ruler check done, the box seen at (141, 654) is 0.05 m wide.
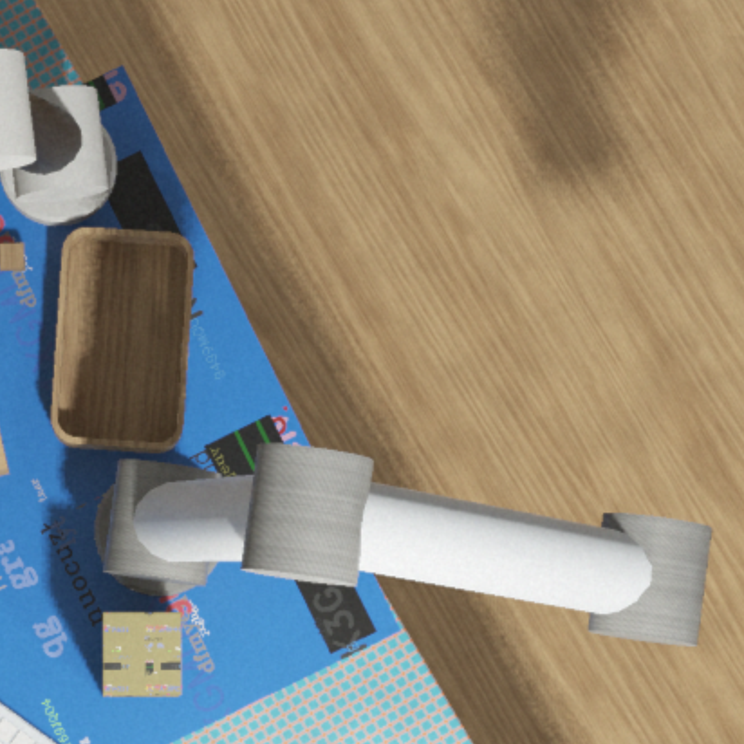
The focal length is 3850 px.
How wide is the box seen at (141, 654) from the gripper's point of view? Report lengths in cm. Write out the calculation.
Real size ≈ 5.0 cm, as given
No estimate is needed, so the answer is 5.0 cm.
